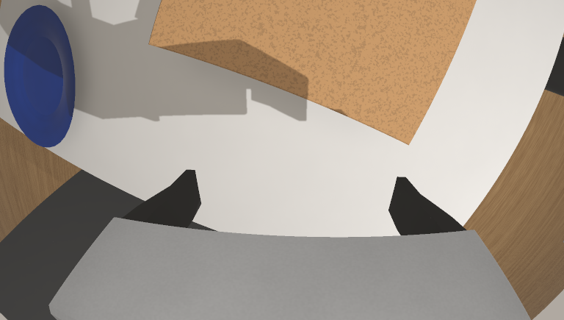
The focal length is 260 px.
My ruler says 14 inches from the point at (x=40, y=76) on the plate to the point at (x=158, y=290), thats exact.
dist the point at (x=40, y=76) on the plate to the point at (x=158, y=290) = 14 inches
